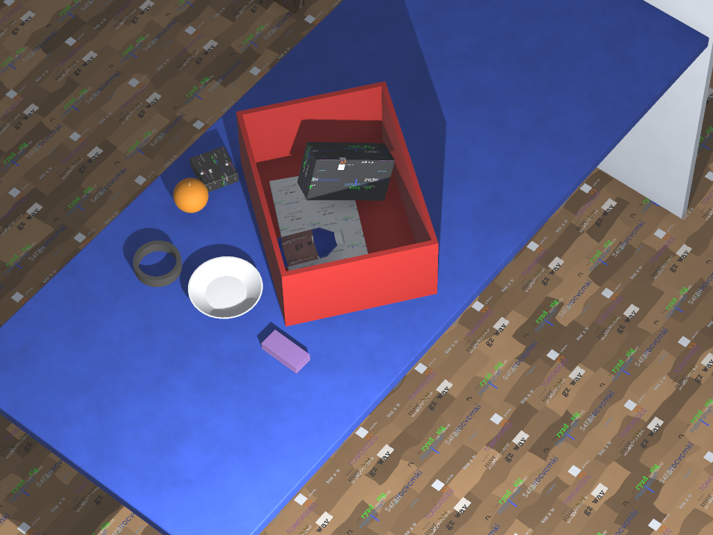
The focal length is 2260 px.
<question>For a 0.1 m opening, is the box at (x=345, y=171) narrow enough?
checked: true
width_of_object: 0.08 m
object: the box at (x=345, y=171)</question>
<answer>yes</answer>
